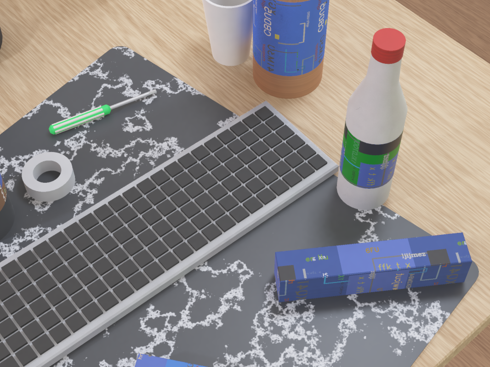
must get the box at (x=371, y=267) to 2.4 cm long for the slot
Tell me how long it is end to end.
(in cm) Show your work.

Distance ≈ 86.6 cm
Opposite edges: (275, 277), (470, 256)
Apparent span = sqrt((470 - 275)^2 + (277 - 256)^2) = 196 px
Focal length ≈ 860 px
Actual span = distance * apparent span / focal length = 86.6 * 196 / 860 = 19.7 cm
